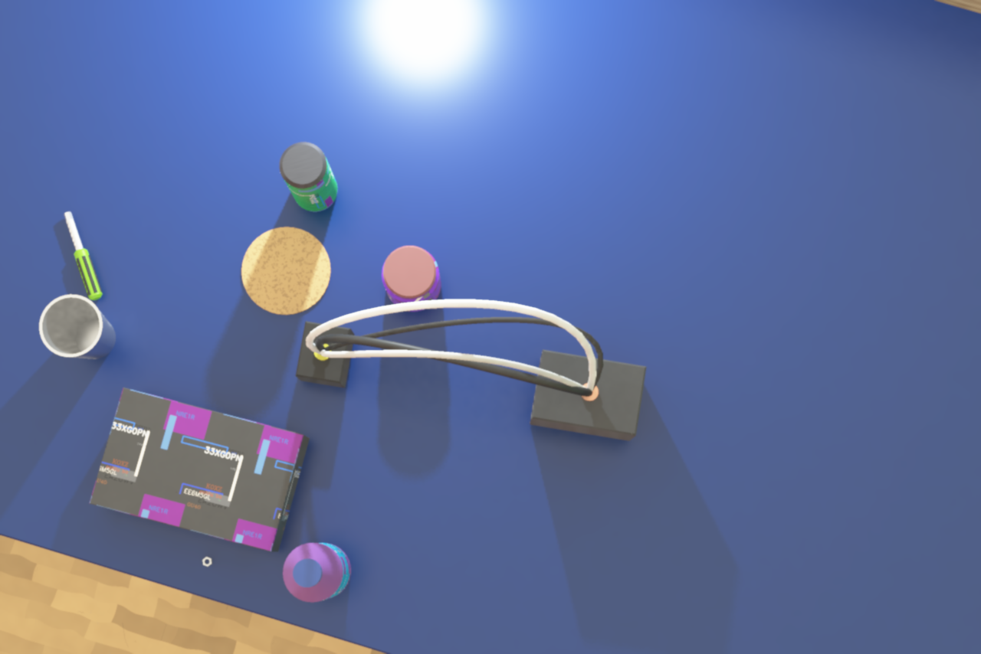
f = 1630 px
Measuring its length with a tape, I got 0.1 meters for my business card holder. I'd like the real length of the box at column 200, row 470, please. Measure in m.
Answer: 0.22 meters.
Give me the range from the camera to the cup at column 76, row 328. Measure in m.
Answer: 1.91 meters.
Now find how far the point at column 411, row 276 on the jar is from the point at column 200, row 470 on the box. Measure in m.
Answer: 0.32 meters.
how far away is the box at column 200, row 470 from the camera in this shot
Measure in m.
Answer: 1.83 meters.
